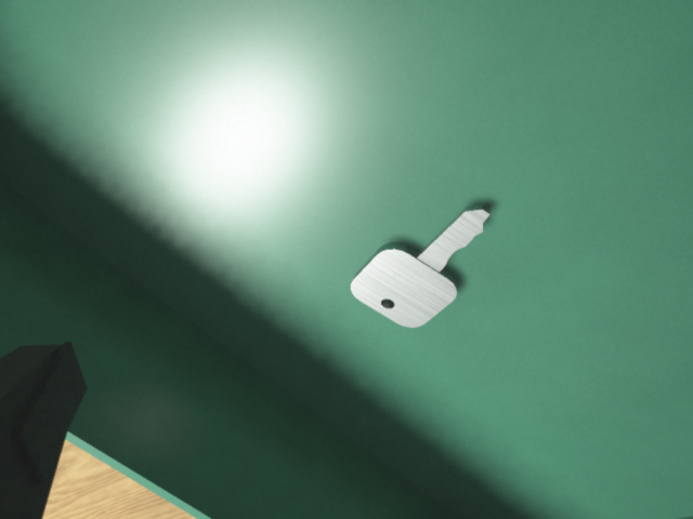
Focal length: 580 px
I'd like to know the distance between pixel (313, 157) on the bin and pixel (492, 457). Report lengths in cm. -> 13cm
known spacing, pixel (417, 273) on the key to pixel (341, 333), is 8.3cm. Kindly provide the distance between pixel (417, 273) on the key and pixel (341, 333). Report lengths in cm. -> 8.3cm
